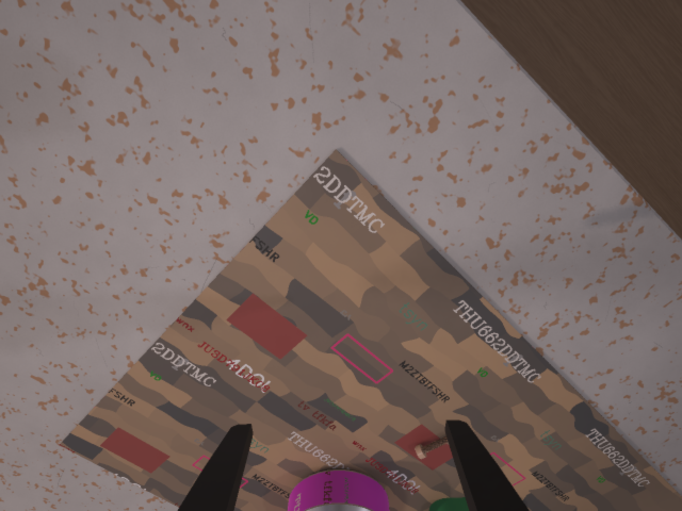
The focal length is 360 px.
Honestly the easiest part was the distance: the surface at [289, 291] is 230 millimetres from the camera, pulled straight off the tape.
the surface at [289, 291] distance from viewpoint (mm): 230
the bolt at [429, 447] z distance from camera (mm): 279
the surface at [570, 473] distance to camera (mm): 301
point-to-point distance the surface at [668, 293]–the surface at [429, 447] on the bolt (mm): 198
